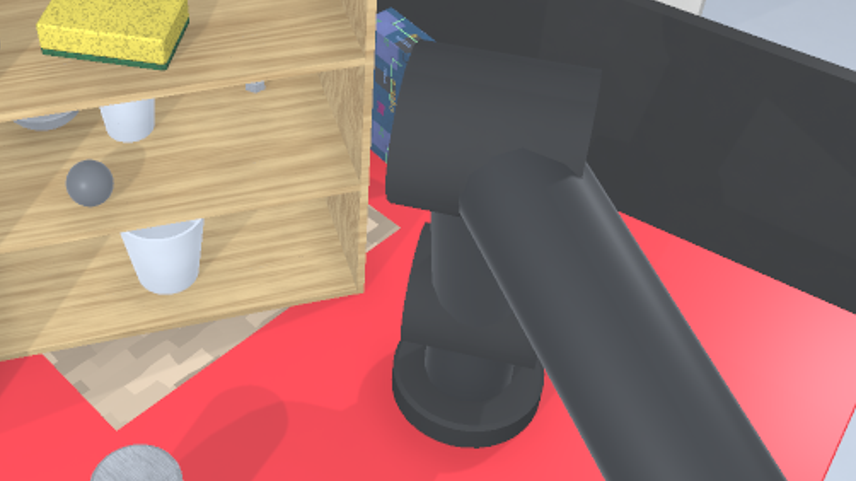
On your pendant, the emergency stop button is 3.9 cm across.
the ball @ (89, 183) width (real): 4 cm.
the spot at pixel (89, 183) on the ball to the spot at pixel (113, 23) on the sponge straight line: 15.4 cm.
